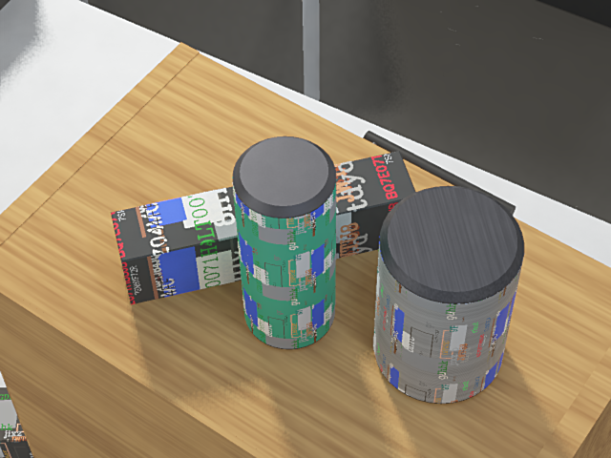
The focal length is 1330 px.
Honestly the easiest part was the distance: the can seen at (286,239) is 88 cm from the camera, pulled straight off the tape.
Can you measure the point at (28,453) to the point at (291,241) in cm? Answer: 59.8 cm
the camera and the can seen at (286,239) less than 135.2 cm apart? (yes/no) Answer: yes
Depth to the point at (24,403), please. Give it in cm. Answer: 120.3 cm
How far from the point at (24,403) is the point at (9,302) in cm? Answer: 19.5 cm
